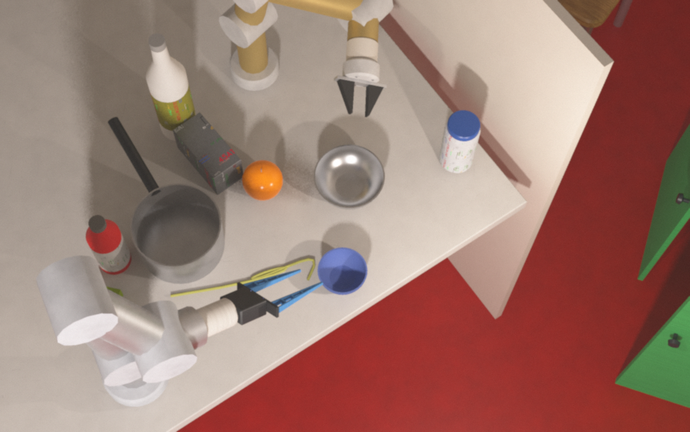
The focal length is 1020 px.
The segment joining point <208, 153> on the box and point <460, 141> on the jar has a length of 0.49 m.
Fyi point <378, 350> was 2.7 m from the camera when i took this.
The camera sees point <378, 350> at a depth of 2.7 m.
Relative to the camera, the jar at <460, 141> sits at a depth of 1.95 m.
